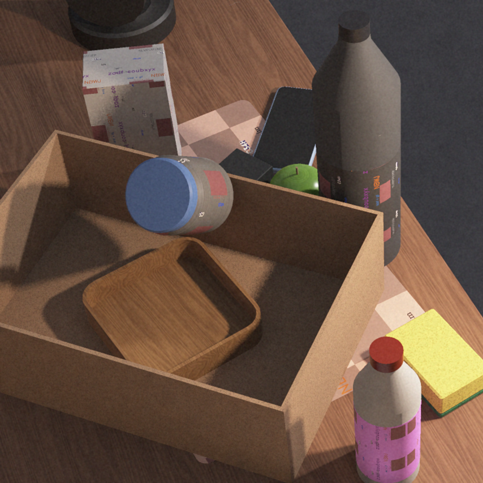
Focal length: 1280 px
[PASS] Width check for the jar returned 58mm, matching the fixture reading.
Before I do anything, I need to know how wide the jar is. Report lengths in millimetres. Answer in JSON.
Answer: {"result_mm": 58}
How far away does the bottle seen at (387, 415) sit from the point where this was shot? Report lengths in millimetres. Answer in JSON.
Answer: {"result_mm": 835}
